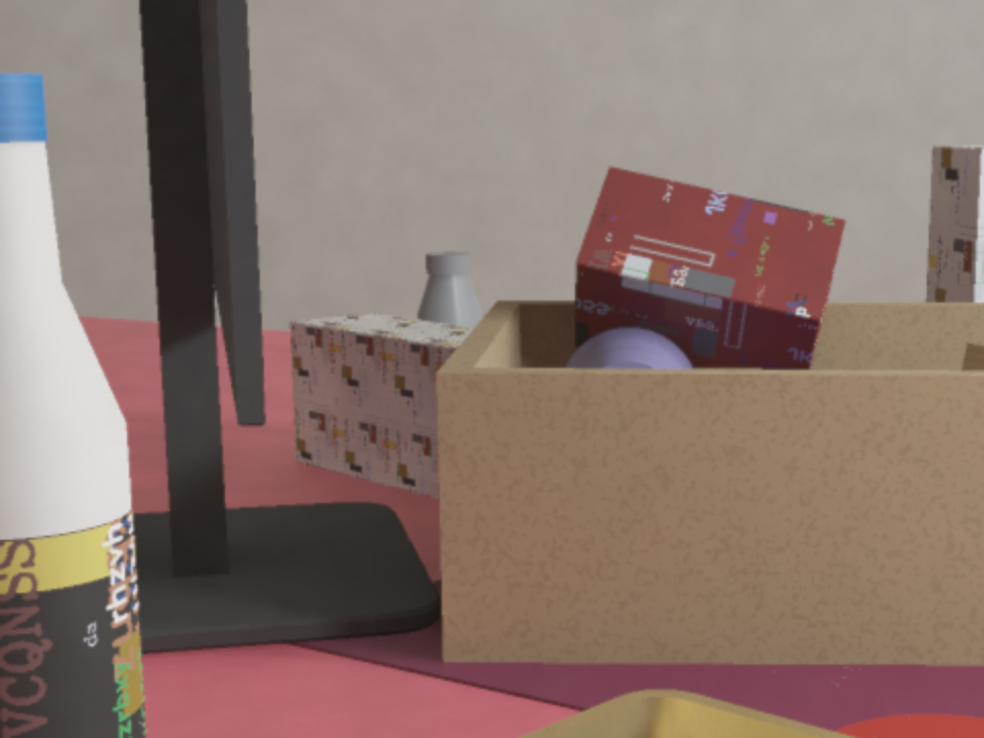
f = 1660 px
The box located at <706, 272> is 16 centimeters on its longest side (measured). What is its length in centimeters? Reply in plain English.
The true length of the box located at <706, 272>, not its pixel size, is 16 centimeters.
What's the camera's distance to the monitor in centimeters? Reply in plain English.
The z-distance from the camera to the monitor is 106.2 centimeters.
